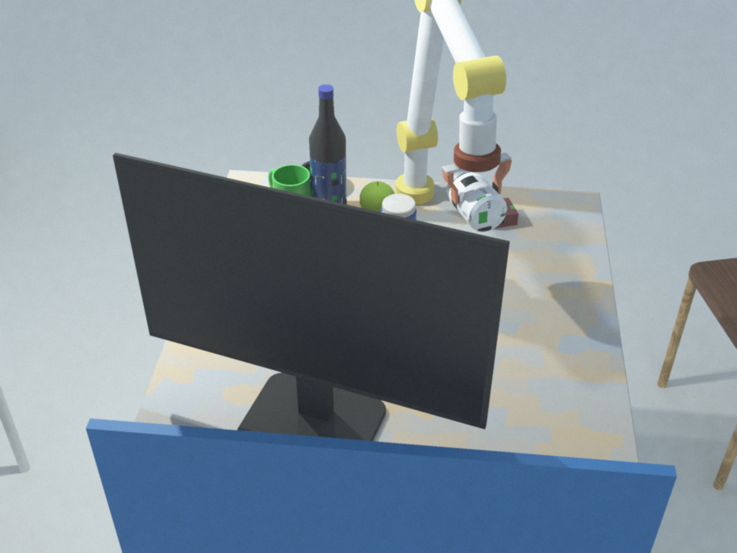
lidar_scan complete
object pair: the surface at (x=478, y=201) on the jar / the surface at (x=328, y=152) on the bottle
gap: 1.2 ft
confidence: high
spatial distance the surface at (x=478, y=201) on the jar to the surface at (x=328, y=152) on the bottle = 1.2 ft
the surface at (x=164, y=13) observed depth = 15.2 ft
